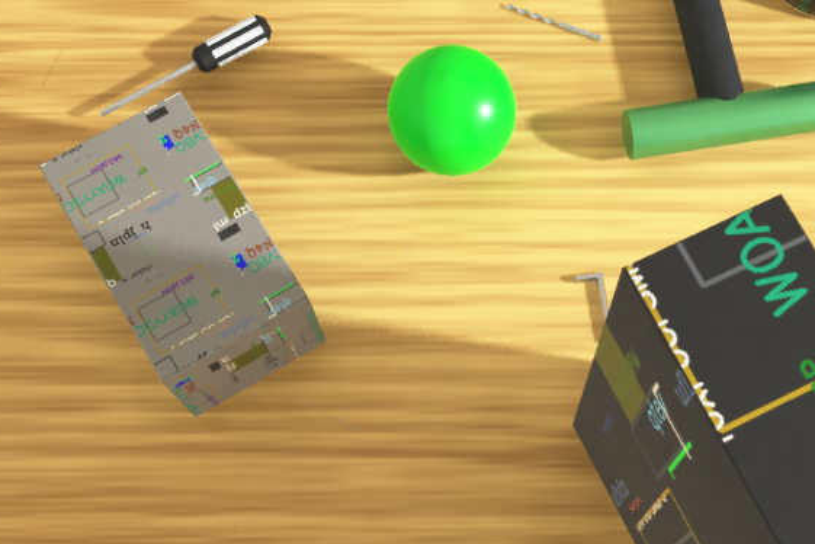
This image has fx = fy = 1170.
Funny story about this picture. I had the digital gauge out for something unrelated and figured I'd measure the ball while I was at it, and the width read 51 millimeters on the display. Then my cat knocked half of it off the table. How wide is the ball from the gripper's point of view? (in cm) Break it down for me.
Real size ≈ 5.1 cm (given)
Answer: 5.1 cm
